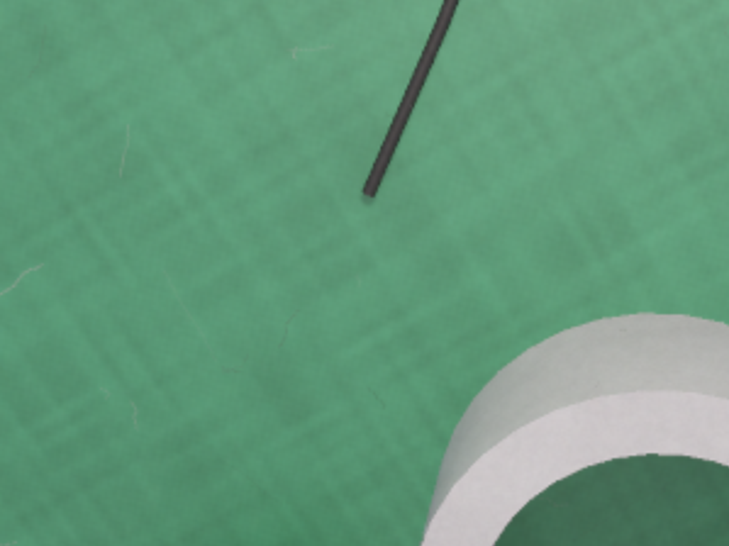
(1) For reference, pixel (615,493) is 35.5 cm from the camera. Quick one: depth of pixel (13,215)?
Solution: 35.7 cm.
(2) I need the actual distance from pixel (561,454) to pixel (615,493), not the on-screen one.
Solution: 5.8 cm.
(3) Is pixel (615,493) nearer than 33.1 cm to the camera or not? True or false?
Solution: False.
